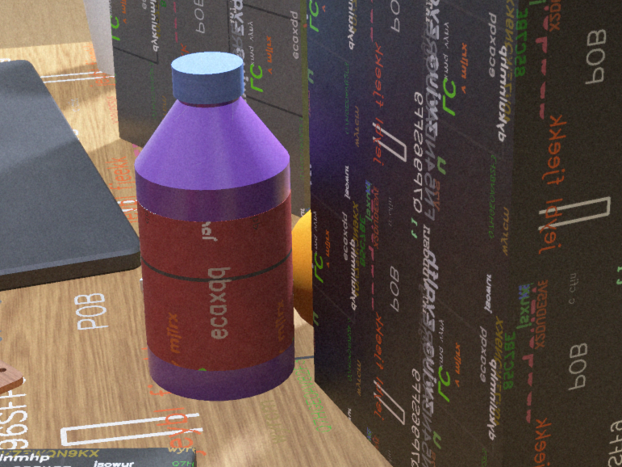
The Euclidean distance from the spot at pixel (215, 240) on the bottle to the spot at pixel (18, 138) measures 33.9 centimetres.
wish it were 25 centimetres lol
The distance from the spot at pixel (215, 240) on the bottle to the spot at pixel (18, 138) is 33.9 centimetres.
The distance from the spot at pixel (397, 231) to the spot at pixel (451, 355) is 5.3 centimetres.
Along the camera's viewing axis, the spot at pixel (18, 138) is 94.5 centimetres out.
